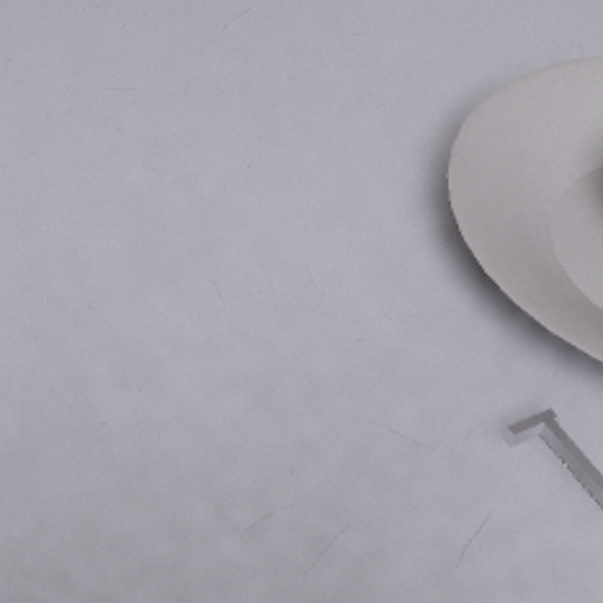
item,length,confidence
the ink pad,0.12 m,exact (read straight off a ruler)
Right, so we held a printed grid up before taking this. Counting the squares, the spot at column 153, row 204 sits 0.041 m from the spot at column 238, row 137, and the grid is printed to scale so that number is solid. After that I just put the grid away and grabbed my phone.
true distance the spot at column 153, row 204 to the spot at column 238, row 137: 0.041 m
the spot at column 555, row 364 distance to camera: 0.312 m
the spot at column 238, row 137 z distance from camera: 0.372 m
